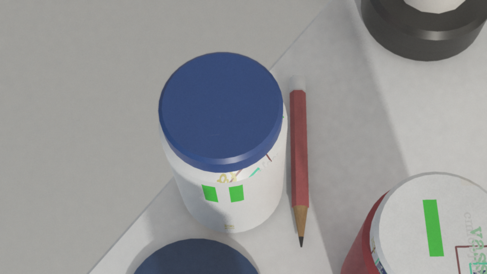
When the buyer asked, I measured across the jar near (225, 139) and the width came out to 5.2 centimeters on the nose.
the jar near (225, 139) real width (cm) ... 5.2
